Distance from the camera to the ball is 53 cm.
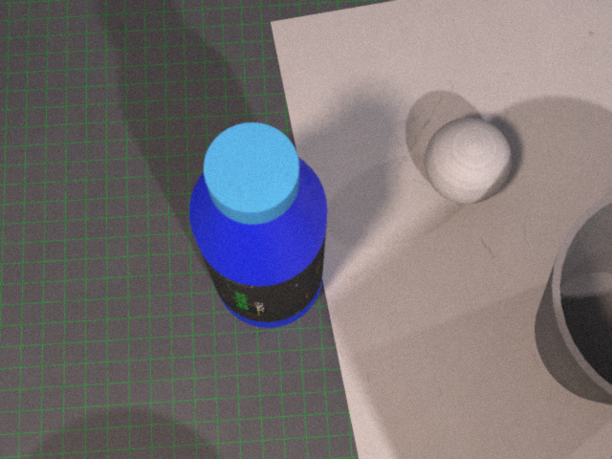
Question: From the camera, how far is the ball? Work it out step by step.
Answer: Distance ≈ 53.0 cm, as given
So the depth is 53.0 cm.
